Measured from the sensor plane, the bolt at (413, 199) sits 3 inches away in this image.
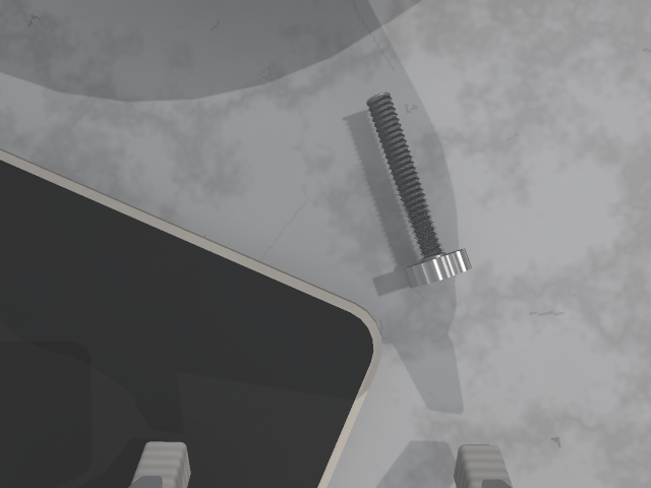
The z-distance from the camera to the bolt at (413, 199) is 3 inches.
